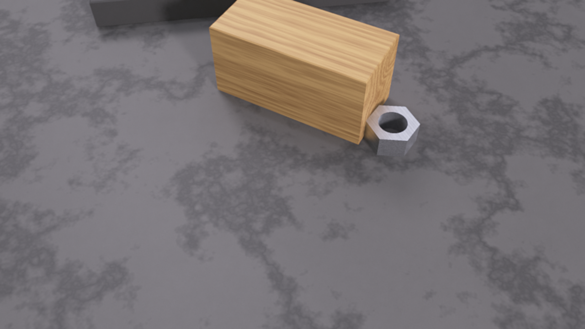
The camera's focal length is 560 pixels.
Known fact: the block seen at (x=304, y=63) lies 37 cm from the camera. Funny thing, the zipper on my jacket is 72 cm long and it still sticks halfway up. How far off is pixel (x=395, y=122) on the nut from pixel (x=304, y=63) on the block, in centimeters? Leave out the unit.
8.3
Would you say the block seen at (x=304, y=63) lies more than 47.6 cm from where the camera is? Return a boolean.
False
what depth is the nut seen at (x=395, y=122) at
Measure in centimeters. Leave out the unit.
40.5
